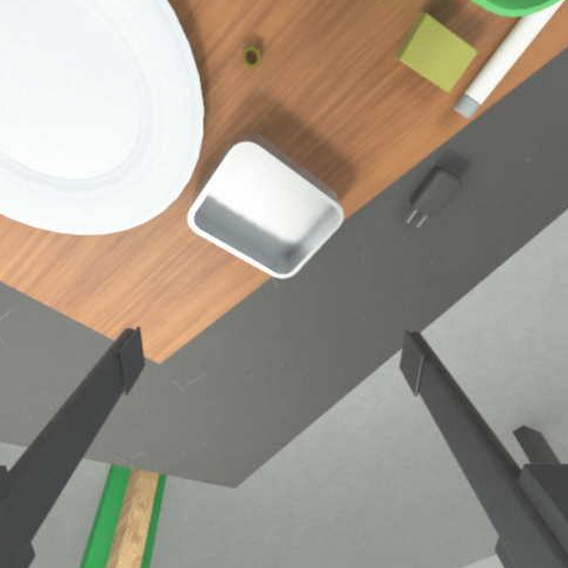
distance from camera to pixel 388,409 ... 199 cm
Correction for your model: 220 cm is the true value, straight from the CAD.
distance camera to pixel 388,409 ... 220 cm
